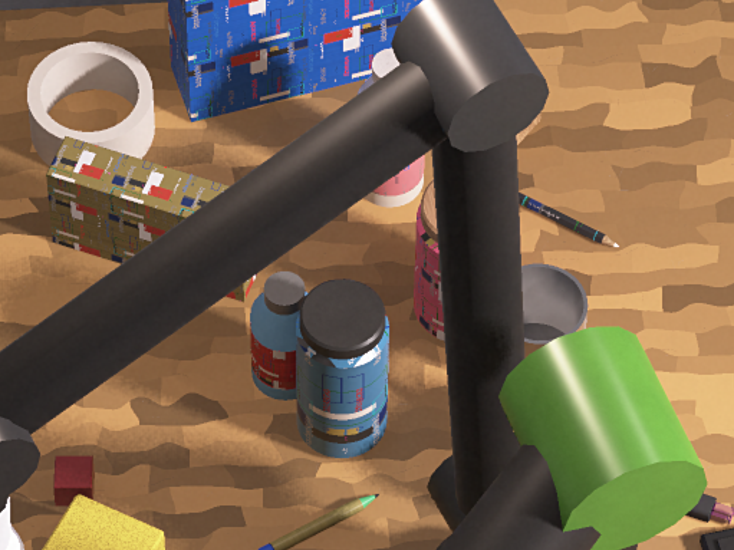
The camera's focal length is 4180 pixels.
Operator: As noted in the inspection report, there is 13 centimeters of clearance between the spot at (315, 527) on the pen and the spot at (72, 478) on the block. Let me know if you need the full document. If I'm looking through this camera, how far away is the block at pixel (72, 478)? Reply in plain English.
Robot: Depth: 219 centimeters.
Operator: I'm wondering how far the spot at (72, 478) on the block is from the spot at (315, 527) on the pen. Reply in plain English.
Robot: No need to estimate: it's 13 centimeters.
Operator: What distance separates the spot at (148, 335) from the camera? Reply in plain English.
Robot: 179 centimeters.
